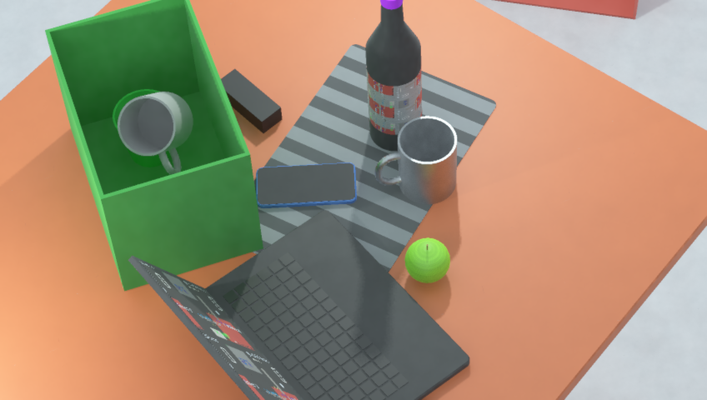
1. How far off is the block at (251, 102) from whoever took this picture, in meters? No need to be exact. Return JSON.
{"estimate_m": 2.8}
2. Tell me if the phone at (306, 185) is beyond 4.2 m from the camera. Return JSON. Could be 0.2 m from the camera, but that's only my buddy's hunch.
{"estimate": false}
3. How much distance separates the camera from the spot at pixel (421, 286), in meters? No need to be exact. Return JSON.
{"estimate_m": 2.6}
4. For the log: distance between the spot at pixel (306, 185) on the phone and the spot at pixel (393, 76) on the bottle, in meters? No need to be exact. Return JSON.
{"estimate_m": 0.2}
